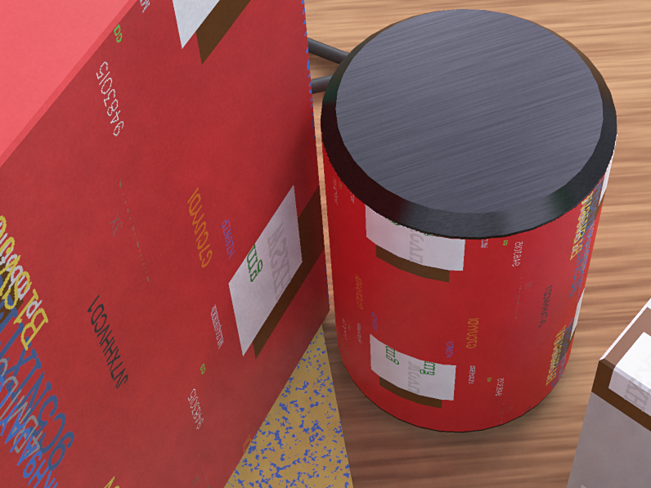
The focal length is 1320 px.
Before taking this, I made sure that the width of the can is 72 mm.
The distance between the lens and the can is 308 mm.
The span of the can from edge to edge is 72 mm.
